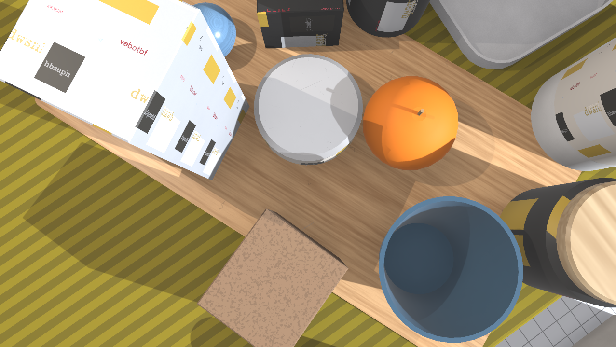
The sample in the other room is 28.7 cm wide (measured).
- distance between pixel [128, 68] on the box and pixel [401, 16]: 22.6 cm.
